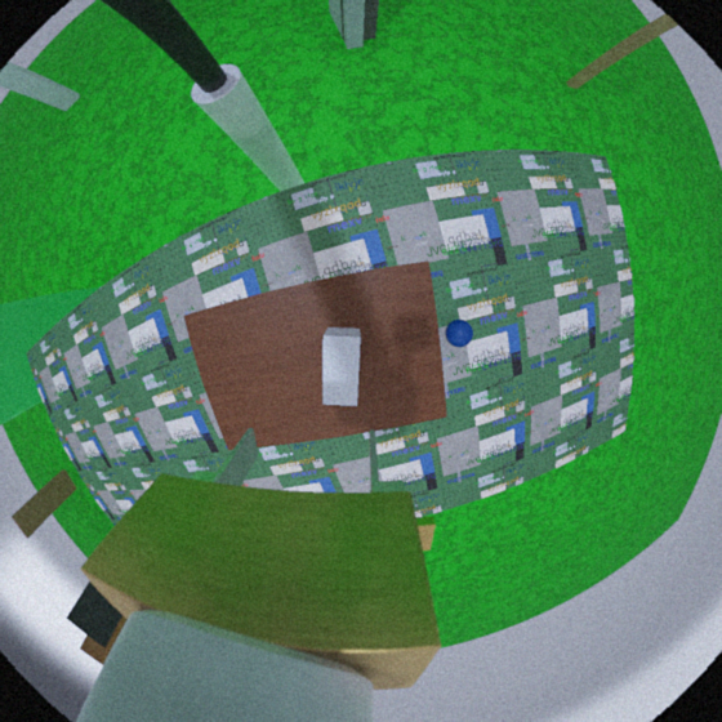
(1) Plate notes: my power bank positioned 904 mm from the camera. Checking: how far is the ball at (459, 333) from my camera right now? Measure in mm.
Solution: 370 mm
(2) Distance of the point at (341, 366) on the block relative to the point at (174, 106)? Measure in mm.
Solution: 1732 mm
